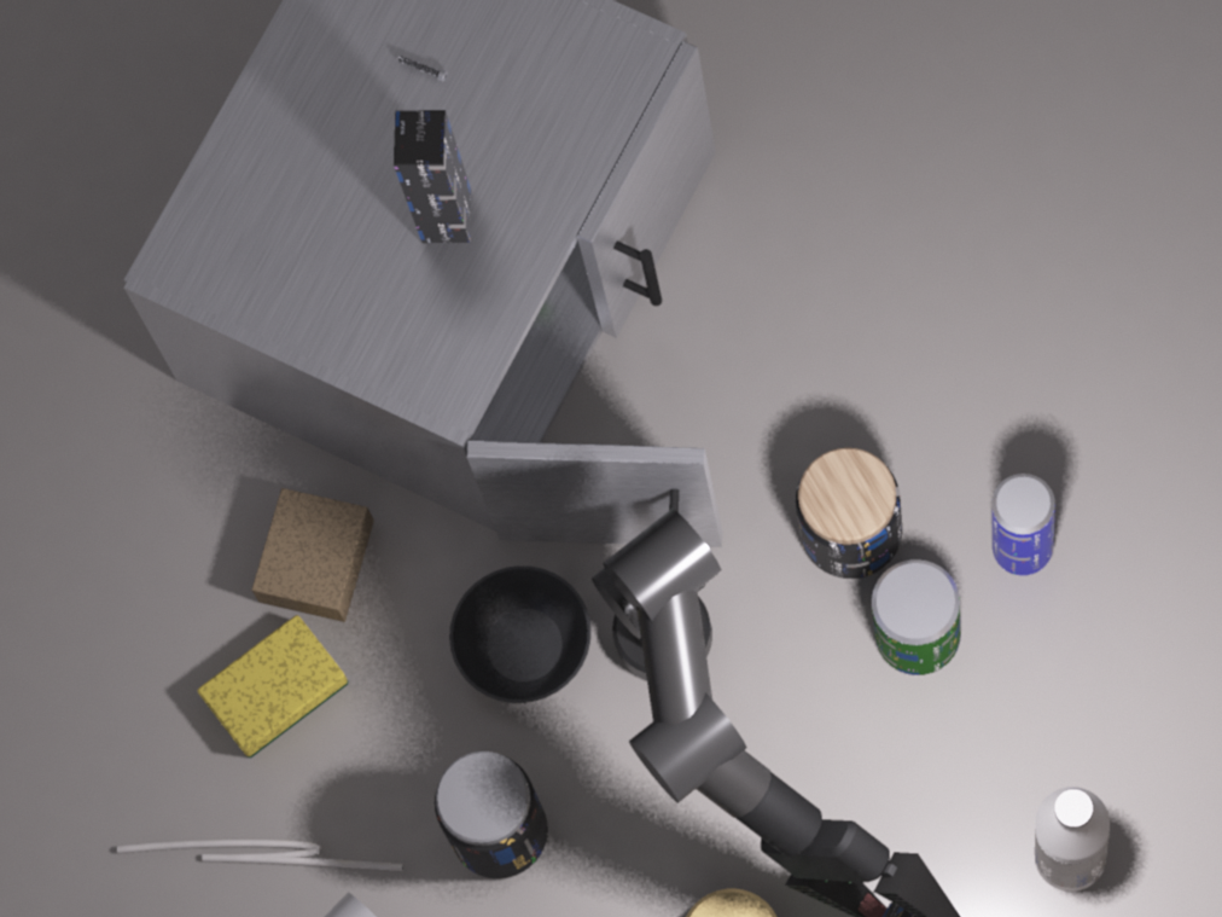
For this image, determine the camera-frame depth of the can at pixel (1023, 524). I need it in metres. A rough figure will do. 3.6 m
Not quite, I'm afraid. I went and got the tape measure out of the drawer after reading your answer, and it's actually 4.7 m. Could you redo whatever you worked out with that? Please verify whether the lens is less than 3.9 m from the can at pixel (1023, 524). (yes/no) No
